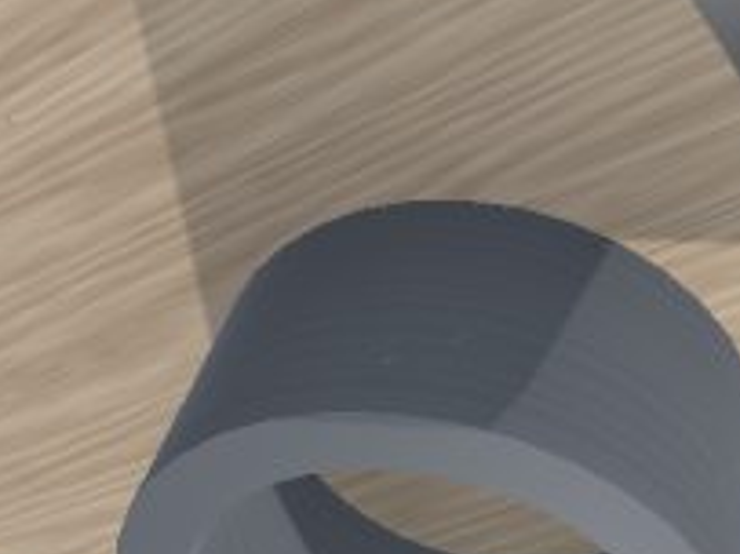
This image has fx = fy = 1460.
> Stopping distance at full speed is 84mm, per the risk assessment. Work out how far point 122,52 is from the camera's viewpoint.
About 229mm.
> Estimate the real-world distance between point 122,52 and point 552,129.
About 66mm.
